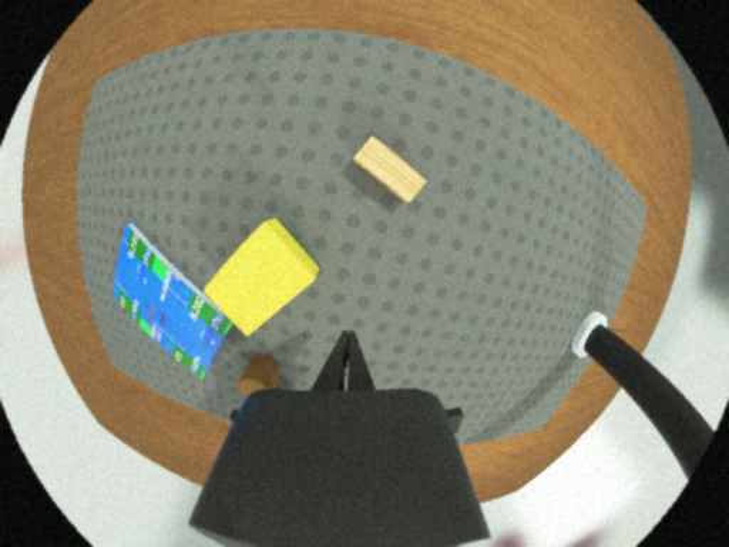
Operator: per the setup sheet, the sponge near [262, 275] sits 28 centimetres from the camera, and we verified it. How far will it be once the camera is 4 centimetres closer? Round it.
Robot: 24 centimetres
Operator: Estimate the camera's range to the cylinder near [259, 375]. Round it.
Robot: 33 centimetres
